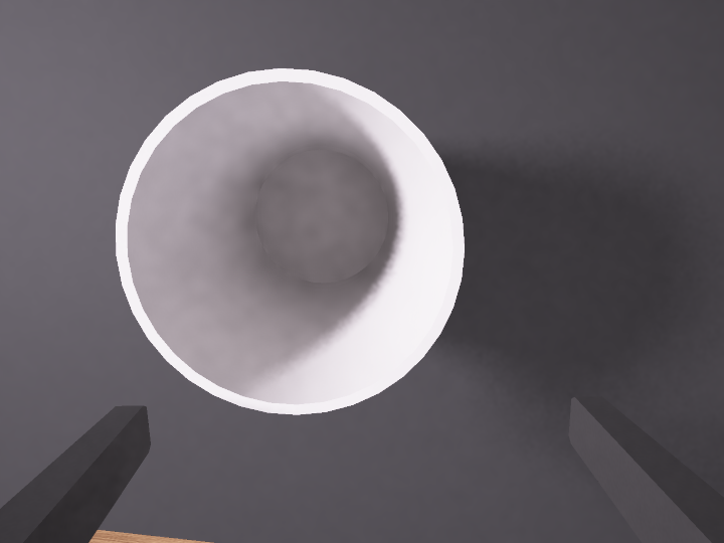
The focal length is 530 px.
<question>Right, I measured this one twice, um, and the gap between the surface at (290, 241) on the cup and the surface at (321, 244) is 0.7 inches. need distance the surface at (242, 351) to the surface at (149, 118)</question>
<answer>around 6.2 inches</answer>
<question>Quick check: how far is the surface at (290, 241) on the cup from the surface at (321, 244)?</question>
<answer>0.7 inches</answer>
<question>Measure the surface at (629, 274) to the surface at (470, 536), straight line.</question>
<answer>around 7.6 inches</answer>
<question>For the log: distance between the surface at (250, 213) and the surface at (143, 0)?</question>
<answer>around 5 inches</answer>
